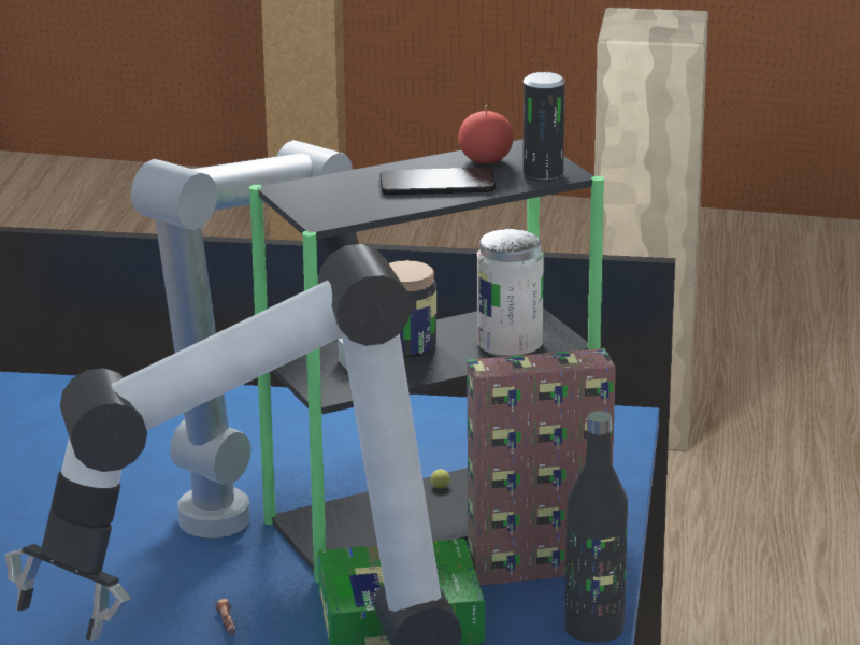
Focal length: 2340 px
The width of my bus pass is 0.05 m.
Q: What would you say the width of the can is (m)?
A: 0.05 m
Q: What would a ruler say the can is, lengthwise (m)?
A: 0.14 m
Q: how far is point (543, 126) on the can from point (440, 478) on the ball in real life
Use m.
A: 0.56 m
